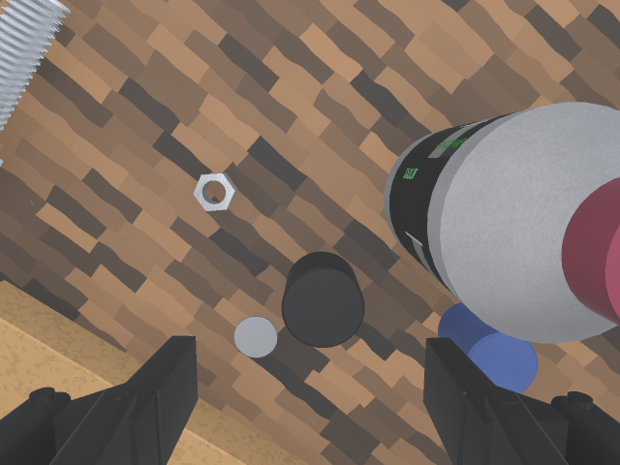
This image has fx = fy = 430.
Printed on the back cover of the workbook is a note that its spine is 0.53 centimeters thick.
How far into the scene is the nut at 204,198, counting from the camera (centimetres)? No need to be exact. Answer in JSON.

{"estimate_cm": 19}

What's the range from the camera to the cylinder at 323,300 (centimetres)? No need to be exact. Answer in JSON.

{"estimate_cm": 17}

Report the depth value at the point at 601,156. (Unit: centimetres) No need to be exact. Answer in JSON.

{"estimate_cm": 9}

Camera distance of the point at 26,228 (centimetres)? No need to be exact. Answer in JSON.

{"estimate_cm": 20}

